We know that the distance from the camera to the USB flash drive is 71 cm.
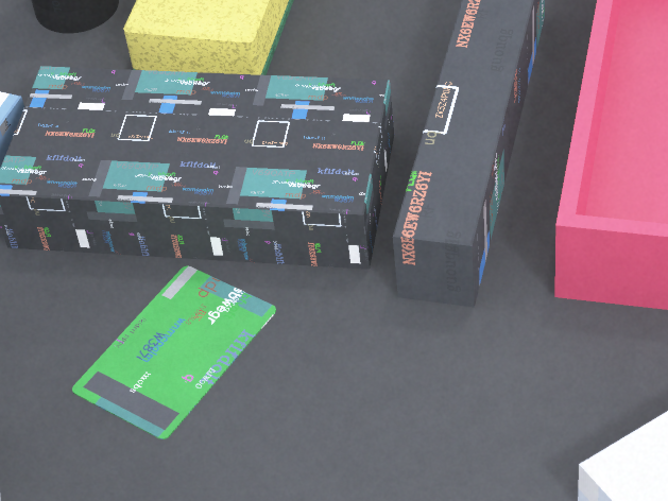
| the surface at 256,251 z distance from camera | 79.9 cm |
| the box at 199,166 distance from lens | 79.8 cm |
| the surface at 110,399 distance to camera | 75.8 cm |
